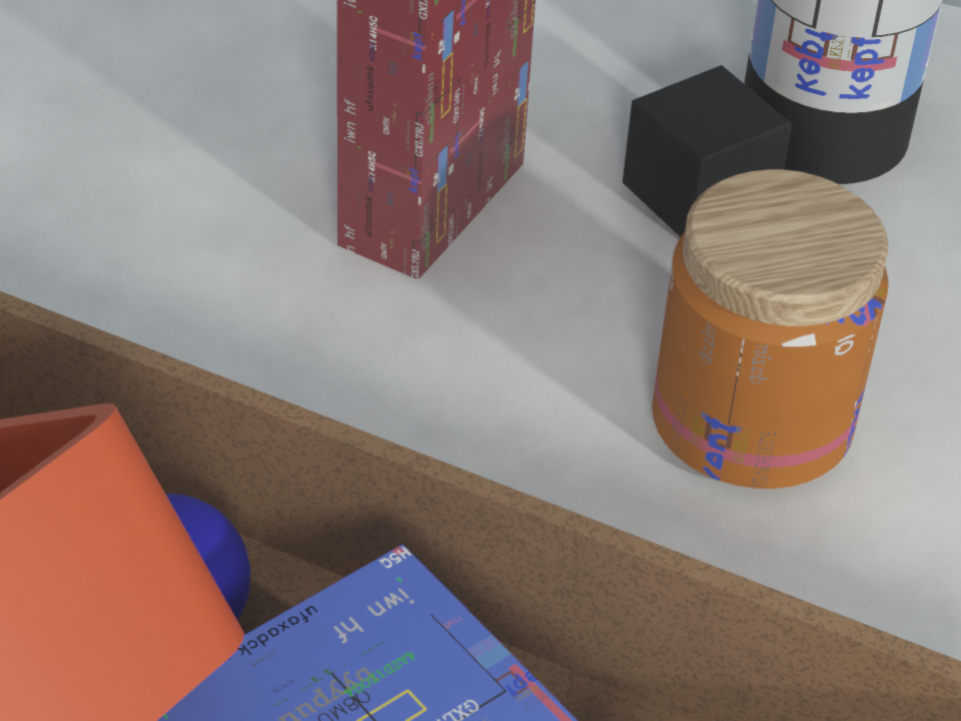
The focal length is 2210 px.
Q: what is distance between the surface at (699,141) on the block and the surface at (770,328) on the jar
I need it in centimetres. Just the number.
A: 15
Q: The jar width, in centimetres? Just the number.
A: 8
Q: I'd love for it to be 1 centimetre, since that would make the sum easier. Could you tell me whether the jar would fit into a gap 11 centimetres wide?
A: yes
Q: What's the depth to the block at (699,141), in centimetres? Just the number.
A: 92
